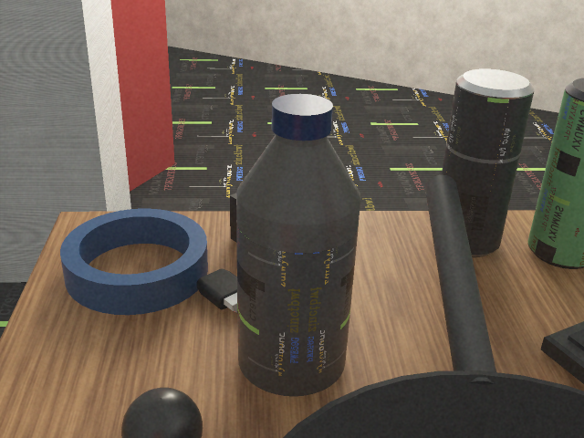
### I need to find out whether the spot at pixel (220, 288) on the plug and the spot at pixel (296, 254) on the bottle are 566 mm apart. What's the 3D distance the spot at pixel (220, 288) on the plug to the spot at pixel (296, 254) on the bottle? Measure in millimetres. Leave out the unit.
131

